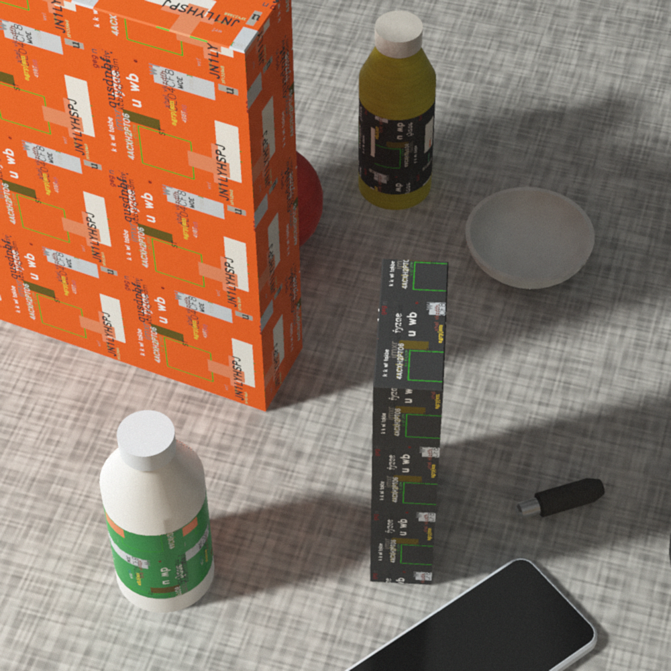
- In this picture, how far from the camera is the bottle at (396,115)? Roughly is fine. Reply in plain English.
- The bottle at (396,115) has a depth from the camera of 117 cm.
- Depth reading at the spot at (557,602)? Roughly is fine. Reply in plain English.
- The scene depth at the spot at (557,602) is 103 cm.
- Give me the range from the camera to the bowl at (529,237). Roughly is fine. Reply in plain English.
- Seen from the camera, the bowl at (529,237) lies at a depth of 121 cm.
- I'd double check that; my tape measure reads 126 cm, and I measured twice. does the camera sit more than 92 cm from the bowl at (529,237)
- Yes.
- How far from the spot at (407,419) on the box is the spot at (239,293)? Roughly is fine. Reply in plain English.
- Taking depth into account, the spot at (407,419) on the box and the spot at (239,293) are 17 cm apart.
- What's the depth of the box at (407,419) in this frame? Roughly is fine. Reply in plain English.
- Along the camera's viewing axis, the box at (407,419) is 96 cm out.
